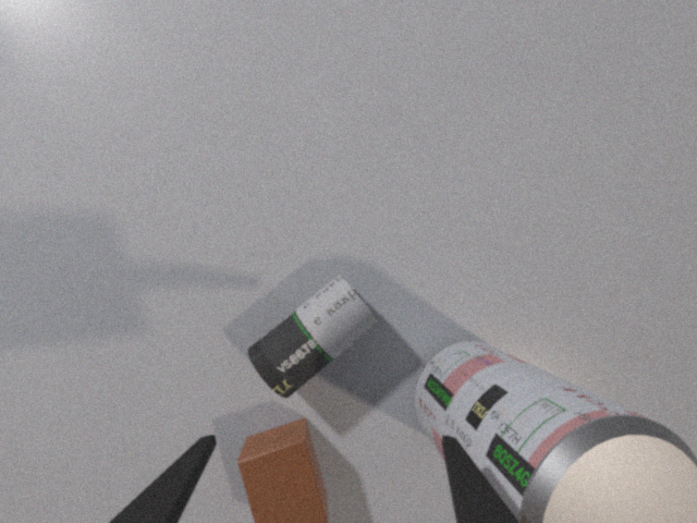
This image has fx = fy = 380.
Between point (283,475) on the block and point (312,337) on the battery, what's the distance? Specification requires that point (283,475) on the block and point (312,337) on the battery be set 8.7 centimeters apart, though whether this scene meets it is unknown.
7 centimeters
